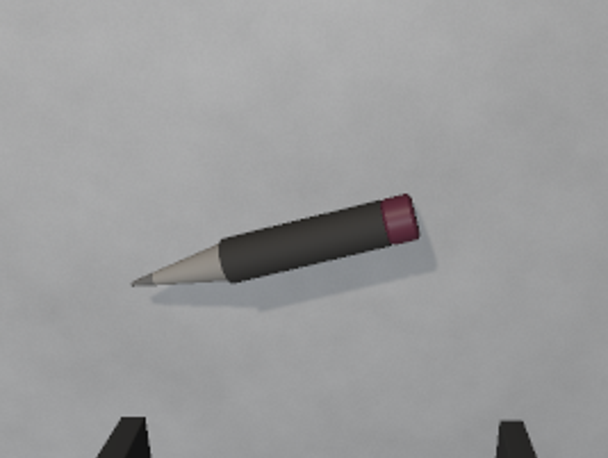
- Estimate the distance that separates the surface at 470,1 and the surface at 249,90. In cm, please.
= 7.3
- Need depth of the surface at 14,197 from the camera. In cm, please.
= 23.7
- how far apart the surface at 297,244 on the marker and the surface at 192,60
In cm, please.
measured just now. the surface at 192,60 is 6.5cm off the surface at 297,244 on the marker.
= 6.5
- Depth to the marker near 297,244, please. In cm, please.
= 21.6
